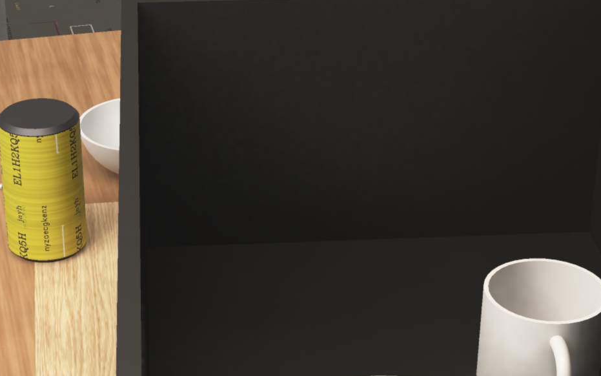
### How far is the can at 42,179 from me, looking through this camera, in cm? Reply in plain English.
It's 123.7 centimetres away.

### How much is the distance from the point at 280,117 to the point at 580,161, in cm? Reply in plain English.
Just about 25.4 centimetres.

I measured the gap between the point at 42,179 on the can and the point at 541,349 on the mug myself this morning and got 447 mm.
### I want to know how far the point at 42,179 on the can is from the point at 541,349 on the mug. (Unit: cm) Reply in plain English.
It's 44.7 centimetres.

